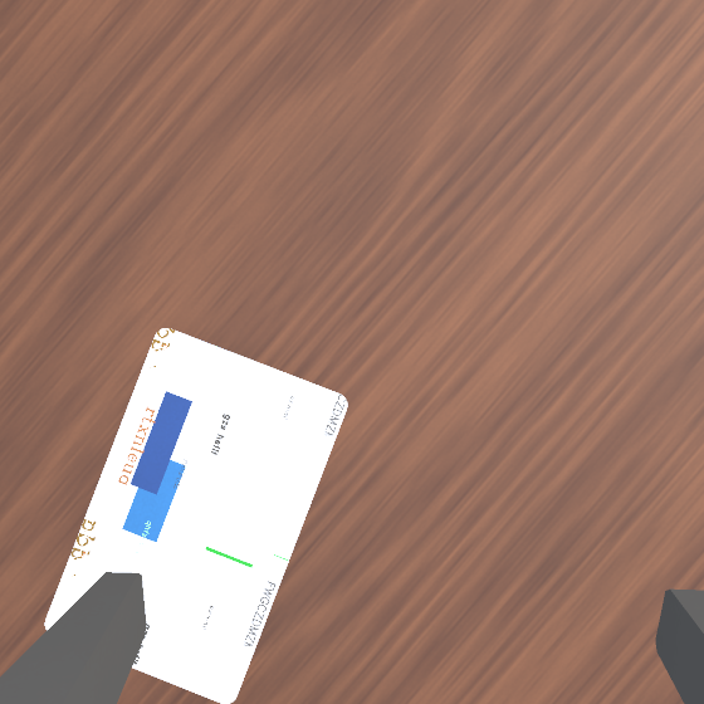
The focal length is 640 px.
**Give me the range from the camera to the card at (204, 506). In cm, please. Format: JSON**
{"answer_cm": 16.8}

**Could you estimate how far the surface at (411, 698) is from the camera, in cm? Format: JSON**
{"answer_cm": 16.7}

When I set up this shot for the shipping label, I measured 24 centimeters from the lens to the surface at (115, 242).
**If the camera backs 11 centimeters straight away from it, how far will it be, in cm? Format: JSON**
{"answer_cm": 35}

